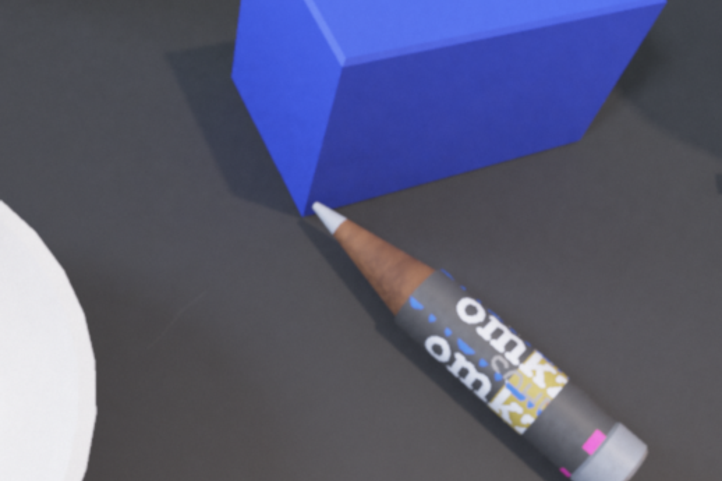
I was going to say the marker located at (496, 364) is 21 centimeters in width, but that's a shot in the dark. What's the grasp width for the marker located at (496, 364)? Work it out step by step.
Depth: about 22.6 cm
Endpoints: (447, 369), (495, 315)
Size in the image = sqrt((495 - 447)^2 + (369 - 315)^2) = 72 px
Focal length: about 940 px
True size = depth * size in the image / focal length = 22.6 * 72 / 940 = 1.7 cm
